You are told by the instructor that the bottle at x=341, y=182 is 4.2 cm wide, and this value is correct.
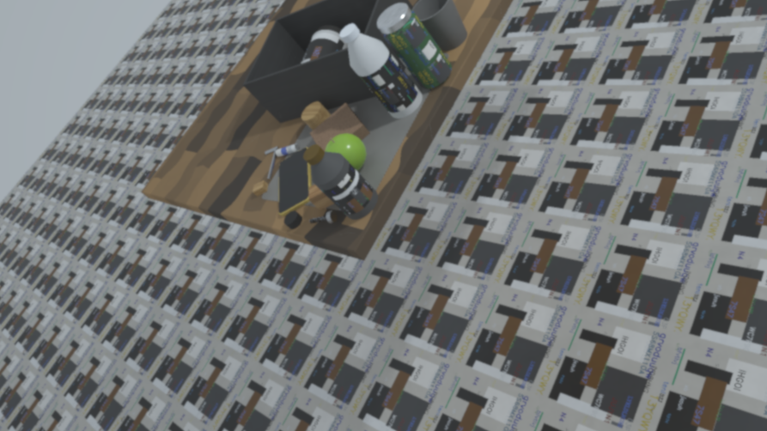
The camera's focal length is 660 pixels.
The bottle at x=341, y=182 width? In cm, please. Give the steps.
Real size ≈ 4.2 cm (from the question)
No estimate is needed, so the answer is 4.2 cm.
